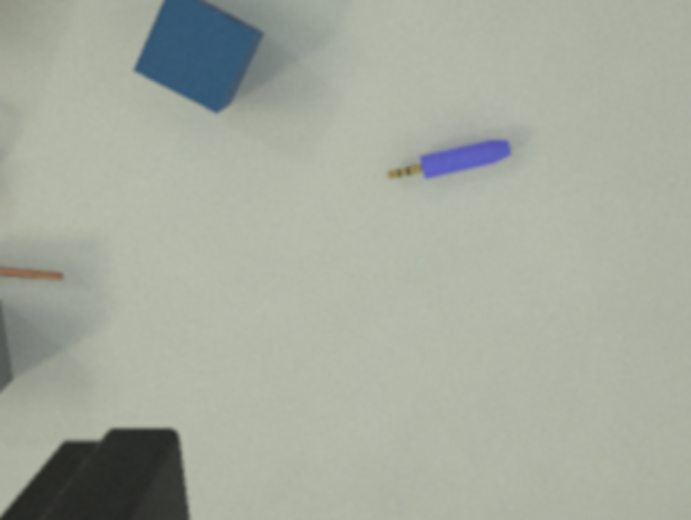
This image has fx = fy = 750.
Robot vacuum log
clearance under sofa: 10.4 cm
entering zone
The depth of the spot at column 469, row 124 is 29.4 cm.
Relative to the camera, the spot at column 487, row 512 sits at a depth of 34.7 cm.
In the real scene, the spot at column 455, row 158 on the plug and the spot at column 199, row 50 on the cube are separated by 10.2 cm, point to point.
